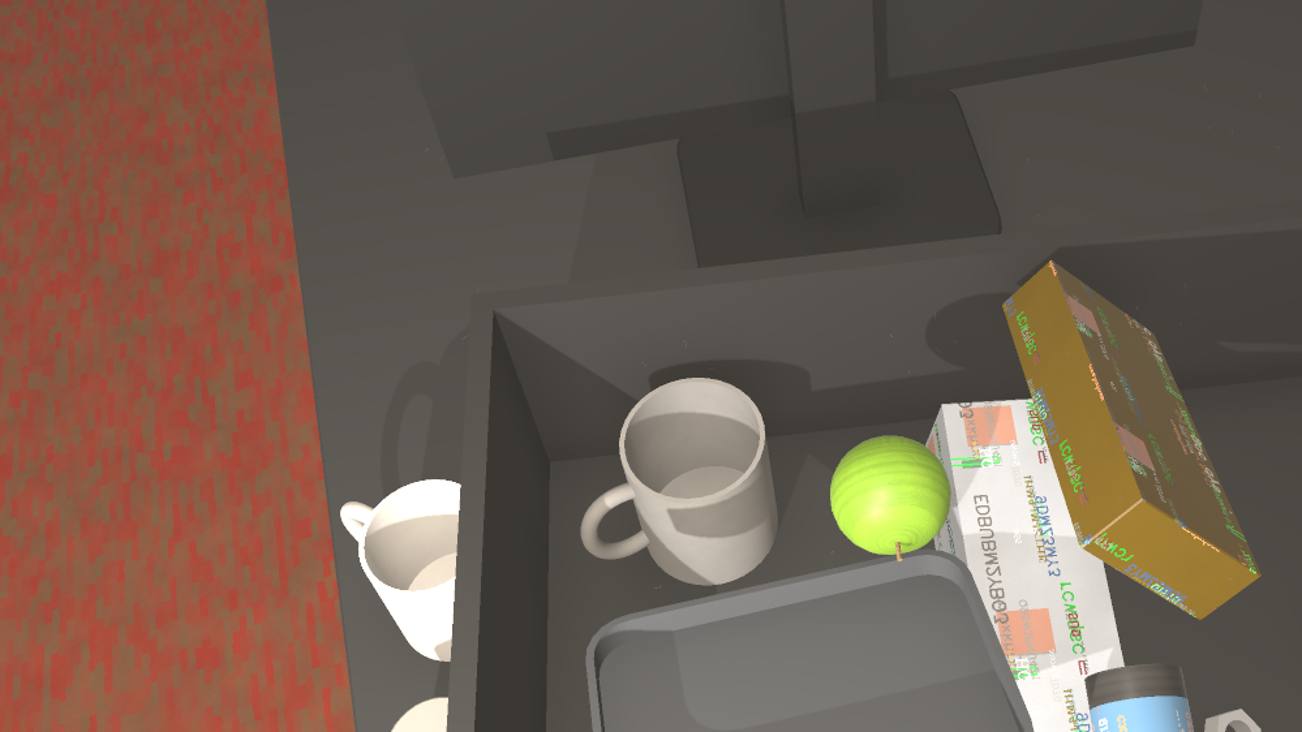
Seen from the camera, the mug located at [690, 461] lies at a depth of 95.7cm.
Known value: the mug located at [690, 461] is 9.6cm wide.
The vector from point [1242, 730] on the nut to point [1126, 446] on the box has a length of 20.5cm.
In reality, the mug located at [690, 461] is 9.6cm wide.
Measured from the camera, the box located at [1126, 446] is 73.3cm away.
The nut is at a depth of 81.9cm.
